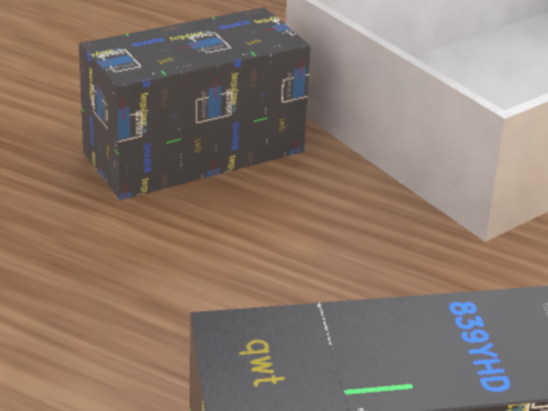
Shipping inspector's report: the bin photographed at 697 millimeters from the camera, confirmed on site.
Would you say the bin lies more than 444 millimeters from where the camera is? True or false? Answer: true
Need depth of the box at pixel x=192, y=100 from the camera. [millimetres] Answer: 540
